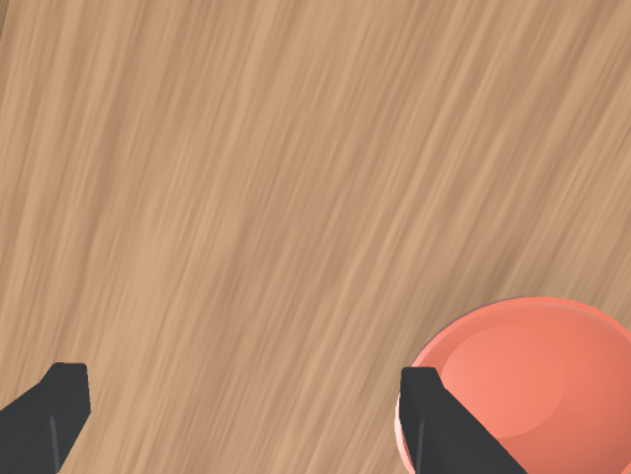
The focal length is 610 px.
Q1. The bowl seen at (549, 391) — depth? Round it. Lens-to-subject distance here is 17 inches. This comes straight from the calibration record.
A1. 17 inches

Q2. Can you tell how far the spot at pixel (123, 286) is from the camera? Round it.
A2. 16 inches

